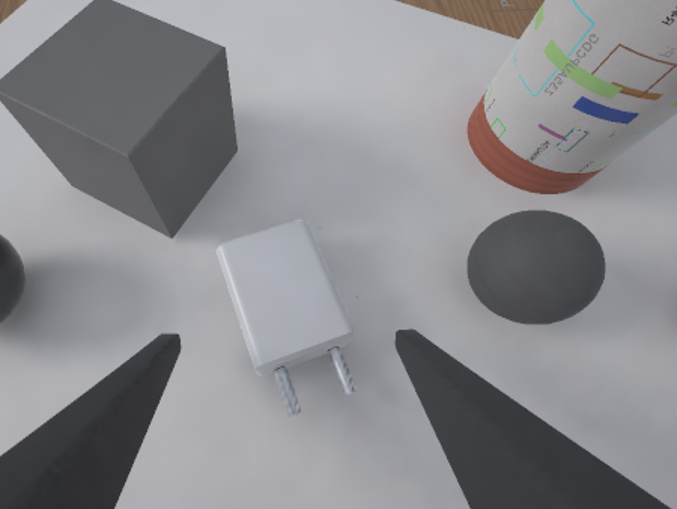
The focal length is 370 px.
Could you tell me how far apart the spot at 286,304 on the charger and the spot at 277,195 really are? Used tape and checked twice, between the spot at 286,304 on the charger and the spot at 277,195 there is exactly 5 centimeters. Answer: 5 centimeters
